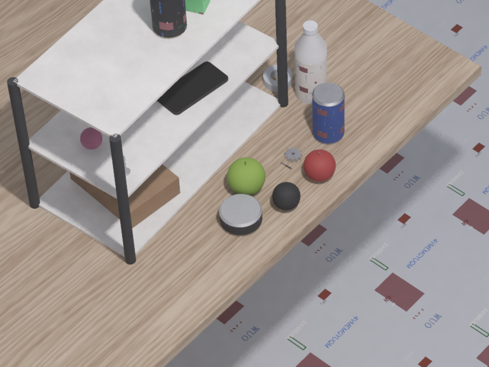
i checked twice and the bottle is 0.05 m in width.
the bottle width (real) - 0.05 m
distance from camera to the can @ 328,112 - 2.92 m
